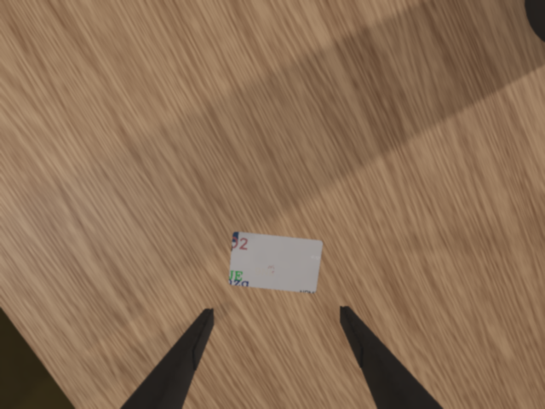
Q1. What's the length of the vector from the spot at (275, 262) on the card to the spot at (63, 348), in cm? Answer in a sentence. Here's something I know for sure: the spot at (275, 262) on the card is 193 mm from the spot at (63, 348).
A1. The segment joining the spot at (275, 262) on the card and the spot at (63, 348) has a length of 19.3 cm.

